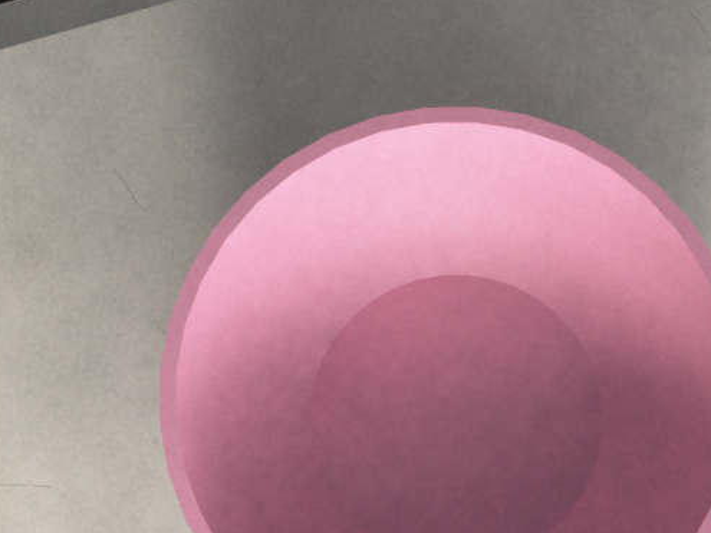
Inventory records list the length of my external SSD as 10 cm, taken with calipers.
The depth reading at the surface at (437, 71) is 58 cm.
